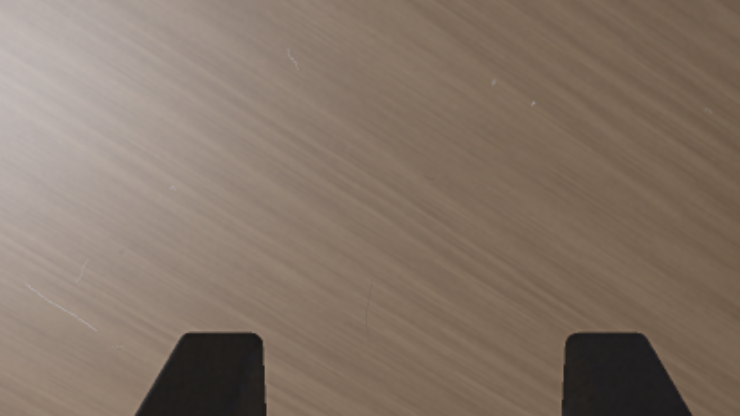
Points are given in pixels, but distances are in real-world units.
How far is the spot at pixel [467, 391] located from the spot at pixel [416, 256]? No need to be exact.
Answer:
7 cm
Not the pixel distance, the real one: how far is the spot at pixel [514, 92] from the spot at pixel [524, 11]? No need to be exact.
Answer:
3 cm
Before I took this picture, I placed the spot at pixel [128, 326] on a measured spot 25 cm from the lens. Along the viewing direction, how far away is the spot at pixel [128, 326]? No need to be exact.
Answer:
25 cm
